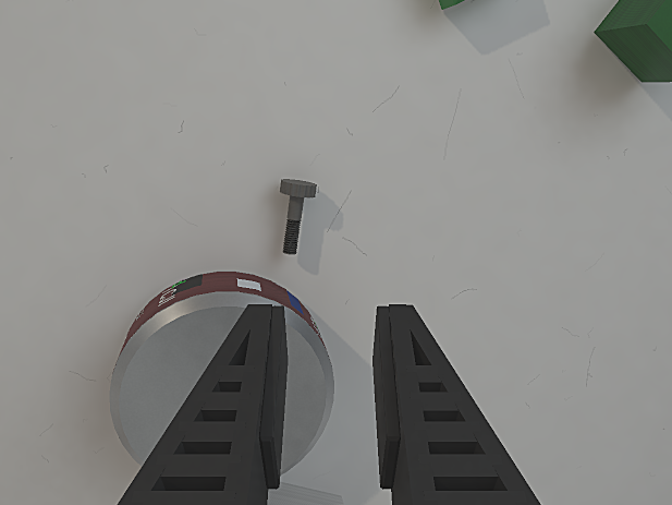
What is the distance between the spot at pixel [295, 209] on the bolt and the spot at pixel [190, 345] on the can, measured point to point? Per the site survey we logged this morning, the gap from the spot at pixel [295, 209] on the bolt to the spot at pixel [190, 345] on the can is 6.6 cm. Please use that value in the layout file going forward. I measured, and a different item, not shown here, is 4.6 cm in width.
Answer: That's given as 6.6 cm.
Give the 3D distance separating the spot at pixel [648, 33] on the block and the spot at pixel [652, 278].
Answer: It comes to 12.1 cm.
